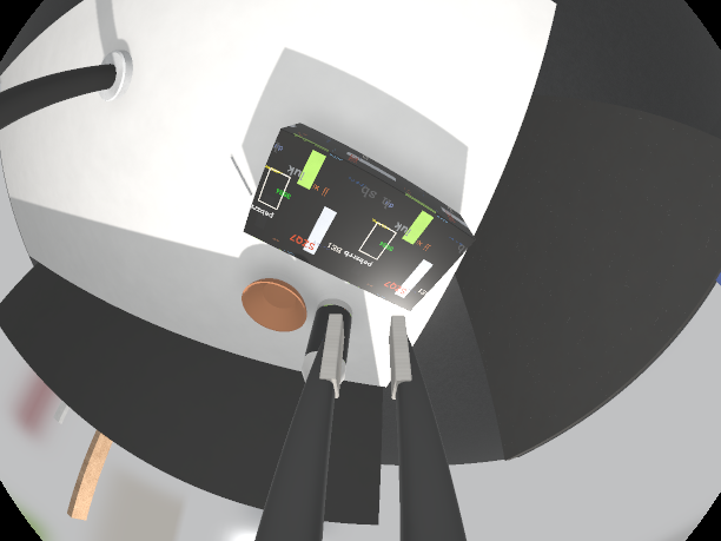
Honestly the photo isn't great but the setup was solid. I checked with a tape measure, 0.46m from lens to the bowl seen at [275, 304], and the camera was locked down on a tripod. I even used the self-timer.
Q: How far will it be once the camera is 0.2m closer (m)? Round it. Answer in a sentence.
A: It works out to 0.26m.
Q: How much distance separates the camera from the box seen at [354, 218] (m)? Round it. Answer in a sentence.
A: The depth is 0.28m.
